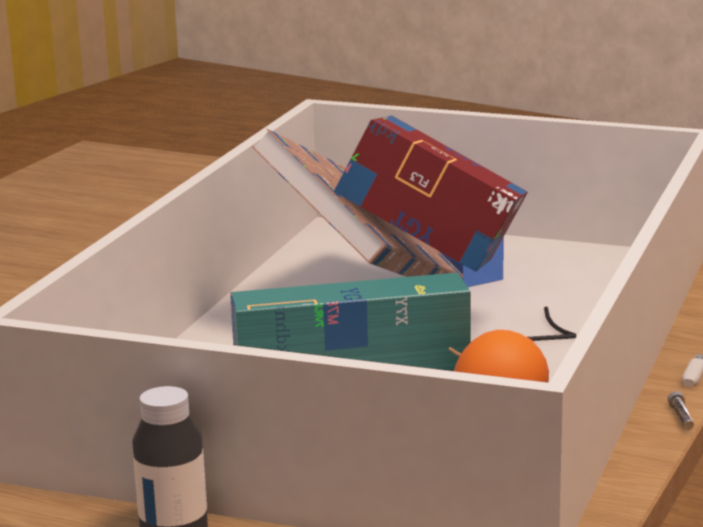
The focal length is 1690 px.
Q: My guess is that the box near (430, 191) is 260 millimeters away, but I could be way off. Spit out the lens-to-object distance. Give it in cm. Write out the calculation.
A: True size ≈ 7.9 cm
Opposite edges: (406, 232), (453, 150)
Apparent size = √((453 - 406)² + (232 - 150)²) = 95 px
Depth = focal length × true size / apparent size = 1690 × 7.9 / 95 = 140.5 cm
